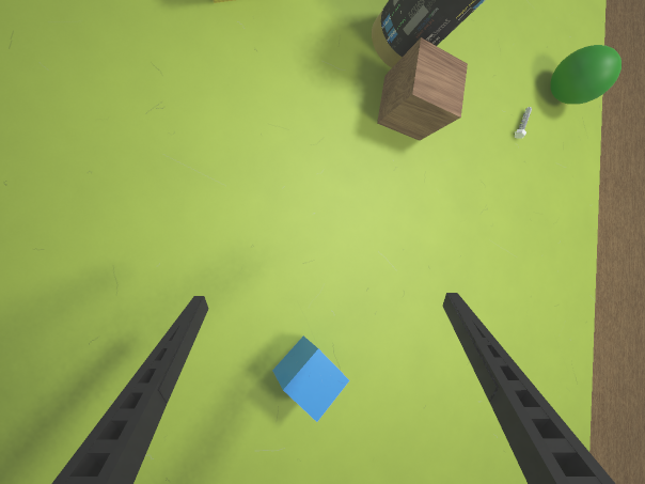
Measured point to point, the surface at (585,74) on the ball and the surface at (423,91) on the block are 22.6 cm apart.
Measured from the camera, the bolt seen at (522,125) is 30.6 cm away.
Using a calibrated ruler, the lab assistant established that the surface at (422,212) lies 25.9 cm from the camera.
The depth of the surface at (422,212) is 25.9 cm.
